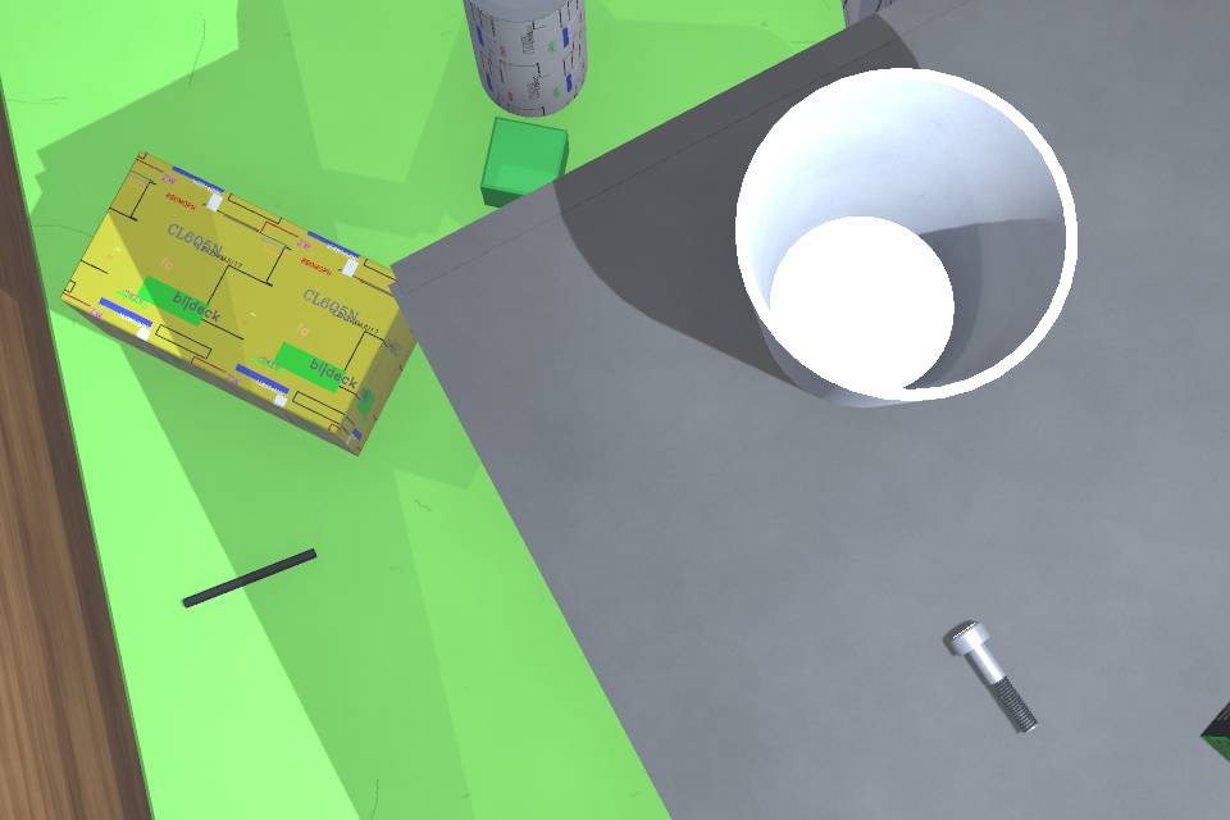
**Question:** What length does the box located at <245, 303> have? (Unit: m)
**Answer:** 0.148

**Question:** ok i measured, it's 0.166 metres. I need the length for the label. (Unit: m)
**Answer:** 0.166

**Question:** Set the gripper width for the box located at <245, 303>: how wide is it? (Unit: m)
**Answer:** 0.09

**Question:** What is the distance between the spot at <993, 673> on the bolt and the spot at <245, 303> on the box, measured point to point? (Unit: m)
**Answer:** 0.439

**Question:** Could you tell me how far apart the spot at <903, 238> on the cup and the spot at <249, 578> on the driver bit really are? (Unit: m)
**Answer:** 0.449

